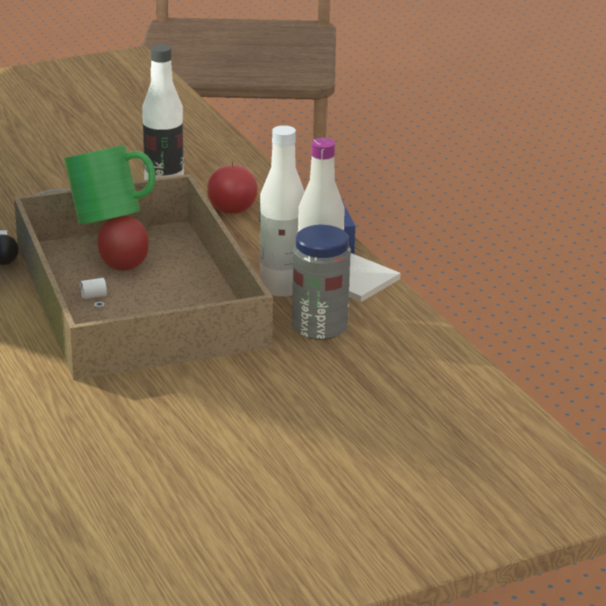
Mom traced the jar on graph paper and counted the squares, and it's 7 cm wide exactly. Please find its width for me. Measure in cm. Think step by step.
Actual span ≈ 7.0 cm, as given
Answer: 7.0 cm
